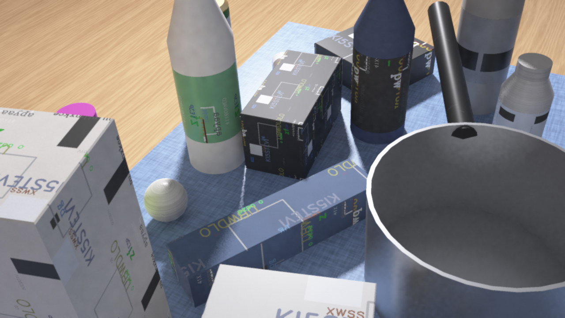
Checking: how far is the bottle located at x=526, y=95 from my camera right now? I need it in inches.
Maybe 20.7 in.
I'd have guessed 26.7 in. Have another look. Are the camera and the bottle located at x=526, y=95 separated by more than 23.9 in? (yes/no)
no
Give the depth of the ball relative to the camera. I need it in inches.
I'd estimate 20 in.
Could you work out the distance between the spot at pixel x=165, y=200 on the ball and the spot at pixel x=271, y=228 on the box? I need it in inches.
My estimate is 4.1 in.
